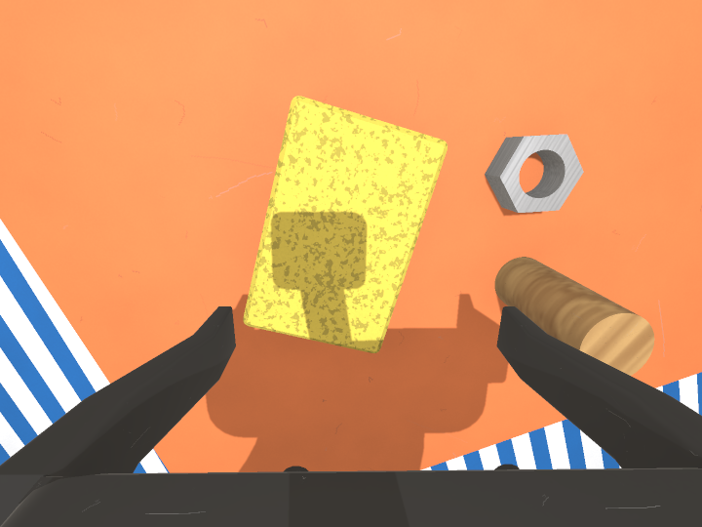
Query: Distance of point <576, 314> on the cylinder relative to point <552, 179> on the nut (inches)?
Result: 2.7 in
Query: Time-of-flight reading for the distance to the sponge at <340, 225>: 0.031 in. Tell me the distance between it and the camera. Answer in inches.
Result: About 5.9 in, going by the photo. Is 0.031 in a typo?
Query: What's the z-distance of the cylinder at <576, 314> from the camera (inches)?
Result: 5.4 in
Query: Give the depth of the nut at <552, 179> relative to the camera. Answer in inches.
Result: 6.9 in
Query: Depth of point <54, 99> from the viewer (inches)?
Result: 6.3 in
